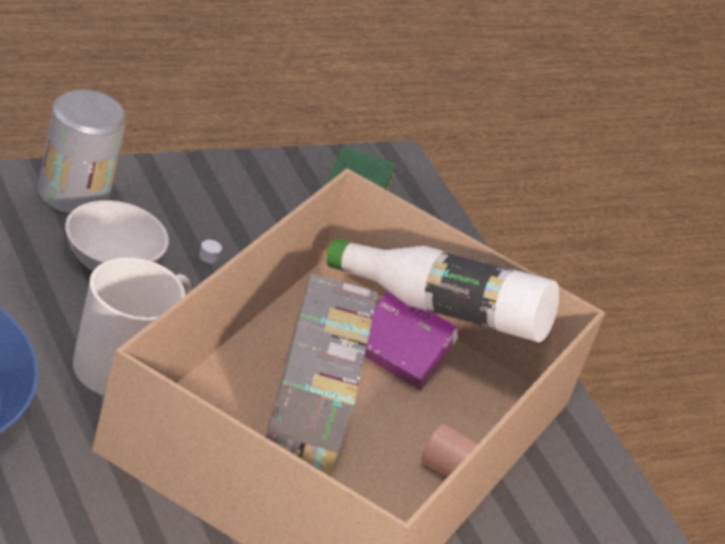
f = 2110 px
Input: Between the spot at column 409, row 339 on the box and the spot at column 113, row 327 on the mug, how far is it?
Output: 1 ft
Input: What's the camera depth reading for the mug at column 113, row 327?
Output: 6 ft
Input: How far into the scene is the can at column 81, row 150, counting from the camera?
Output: 7 ft
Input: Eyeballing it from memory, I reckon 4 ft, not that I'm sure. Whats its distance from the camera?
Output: 7 ft
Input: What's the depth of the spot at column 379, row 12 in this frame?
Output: 15 ft
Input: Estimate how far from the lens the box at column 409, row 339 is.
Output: 7 ft
